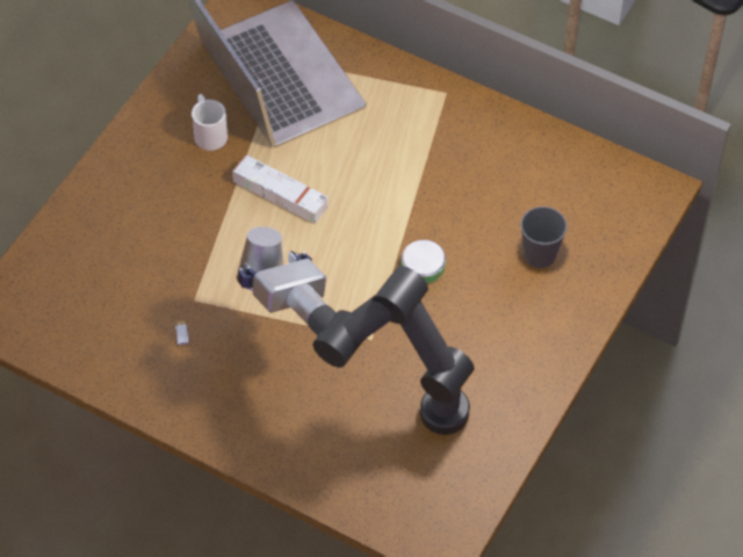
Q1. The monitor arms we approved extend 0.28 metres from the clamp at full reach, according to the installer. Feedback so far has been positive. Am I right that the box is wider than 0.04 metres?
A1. Yes

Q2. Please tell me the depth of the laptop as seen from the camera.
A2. 4.42 metres

